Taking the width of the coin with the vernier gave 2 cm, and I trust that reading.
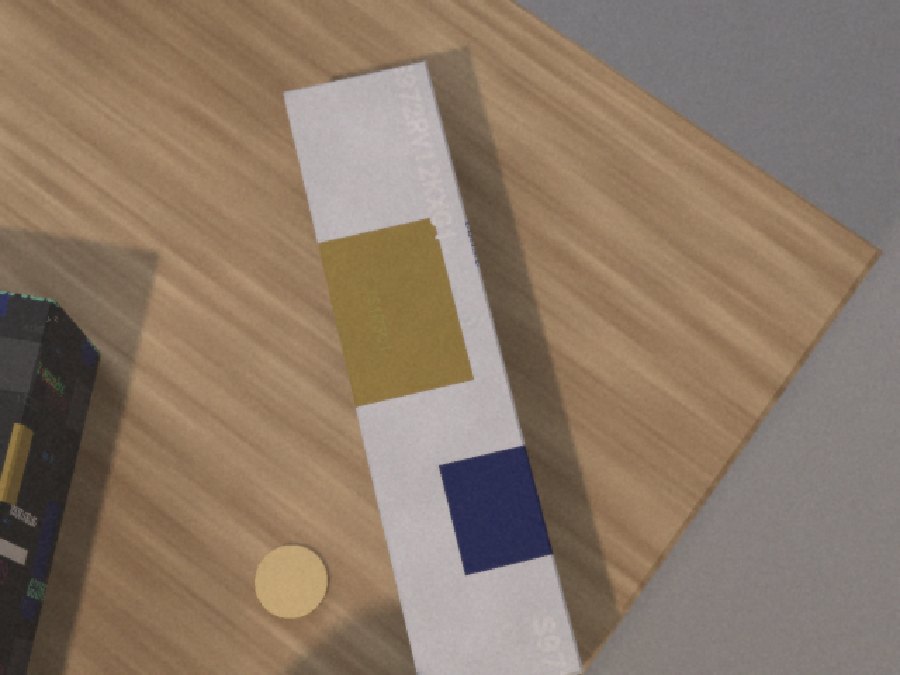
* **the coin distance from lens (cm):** 43
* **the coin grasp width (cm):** 2
